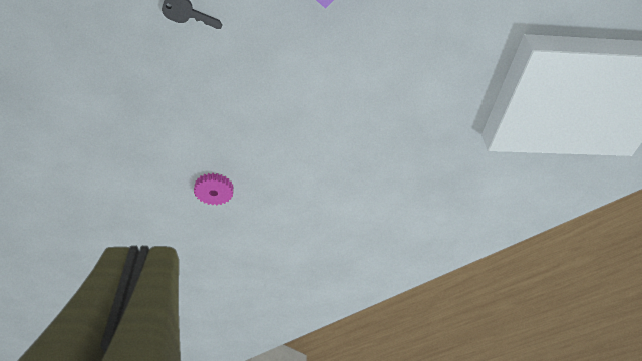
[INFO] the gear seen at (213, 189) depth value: 47.6 centimeters
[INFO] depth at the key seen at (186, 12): 35.2 centimeters
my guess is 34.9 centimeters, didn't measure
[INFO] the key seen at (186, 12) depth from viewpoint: 35.2 centimeters
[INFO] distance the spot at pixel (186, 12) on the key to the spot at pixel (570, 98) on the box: 28.9 centimeters
